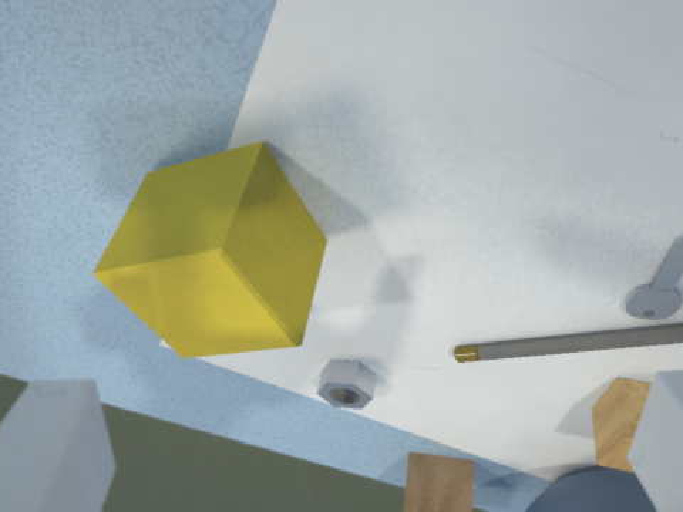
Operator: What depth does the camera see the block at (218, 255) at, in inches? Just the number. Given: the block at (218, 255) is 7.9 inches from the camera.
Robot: 7.9
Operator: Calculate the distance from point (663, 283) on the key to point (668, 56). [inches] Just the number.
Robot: 4.1
